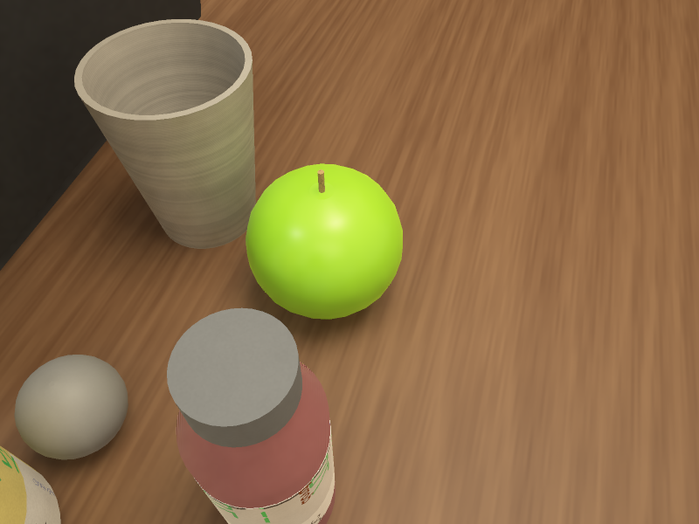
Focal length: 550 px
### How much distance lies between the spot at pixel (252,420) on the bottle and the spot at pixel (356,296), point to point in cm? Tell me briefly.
Just about 11 centimeters.

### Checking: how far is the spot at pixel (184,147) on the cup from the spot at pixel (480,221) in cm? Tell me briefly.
~15.7 centimeters

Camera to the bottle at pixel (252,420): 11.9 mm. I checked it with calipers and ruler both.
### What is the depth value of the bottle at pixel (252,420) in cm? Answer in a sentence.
I think there's been a mix-up: it looks like 11.9 centimeters, not 11.9 mm.

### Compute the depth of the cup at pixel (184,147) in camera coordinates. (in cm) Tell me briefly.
About 22.2 centimeters.

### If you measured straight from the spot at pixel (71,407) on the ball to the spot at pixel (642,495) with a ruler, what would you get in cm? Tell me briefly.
The distance is about 21.3 centimeters.

